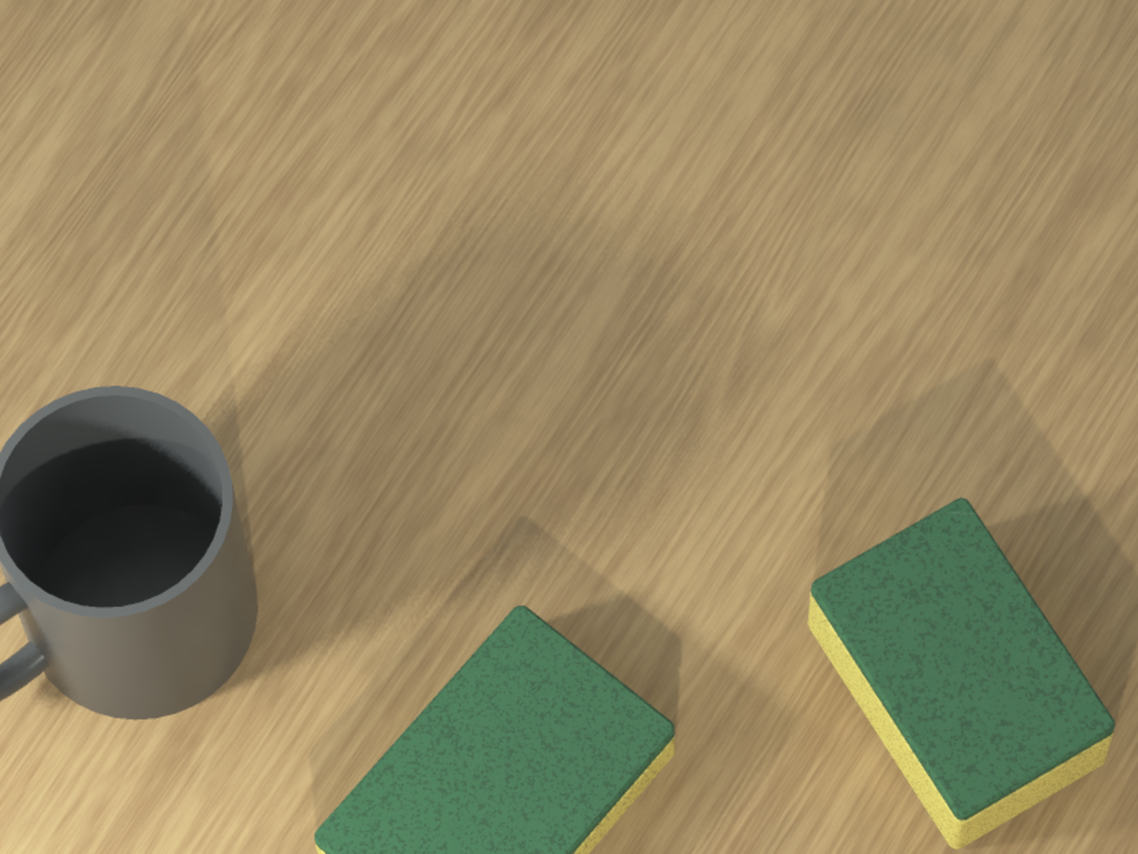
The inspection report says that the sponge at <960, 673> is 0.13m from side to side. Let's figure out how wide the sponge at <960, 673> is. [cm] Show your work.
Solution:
Actual size = 13.0 cm (given)
So the width is 13.0 cm.
